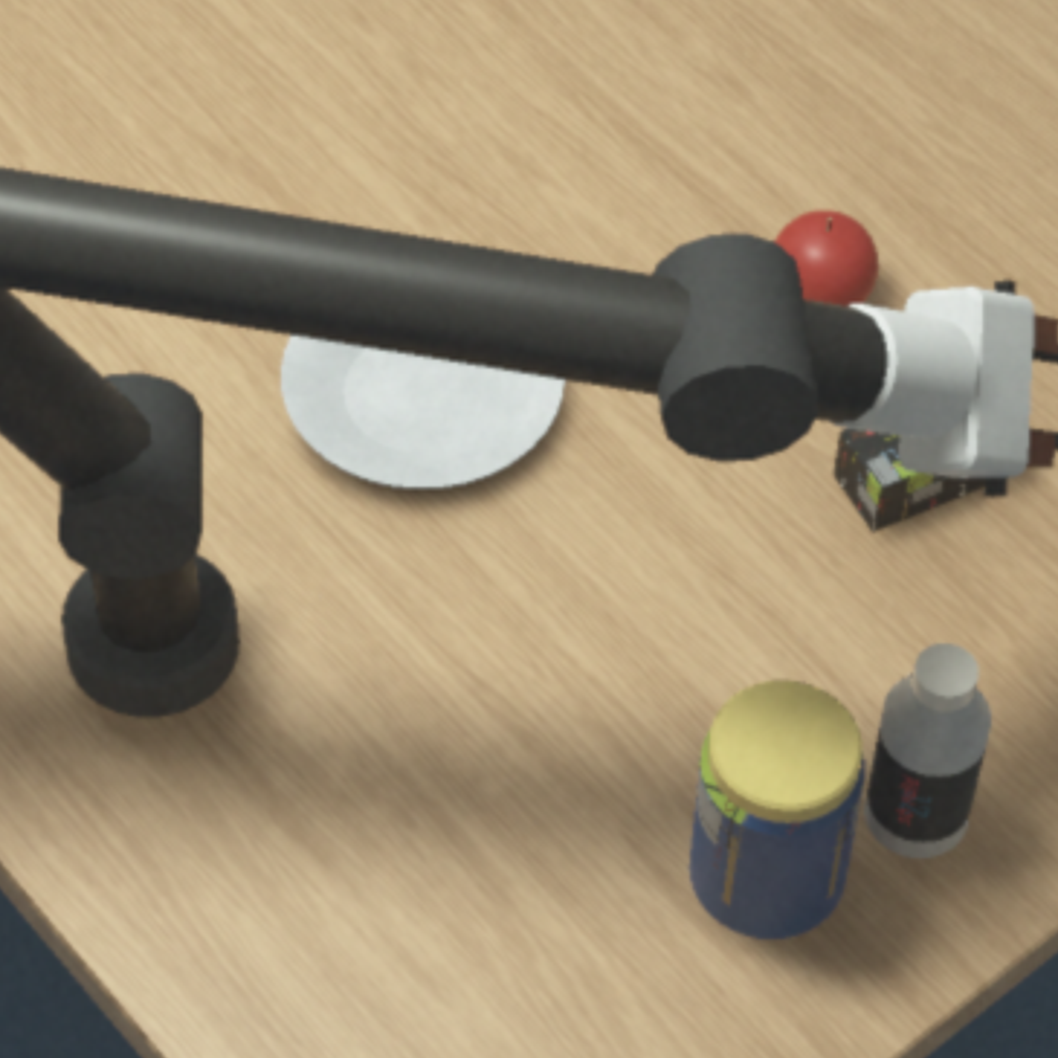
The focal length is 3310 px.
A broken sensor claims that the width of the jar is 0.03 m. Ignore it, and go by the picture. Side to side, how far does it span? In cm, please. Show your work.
Depth ≈ 153.5 cm
Endpoints: (697, 796), (855, 822)
Apparent size = √((855 - 697)² + (822 - 796)²) = 160 px
Real size = depth × apparent size / focal length = 153.5 × 160 / 3310 = 7.4 cm
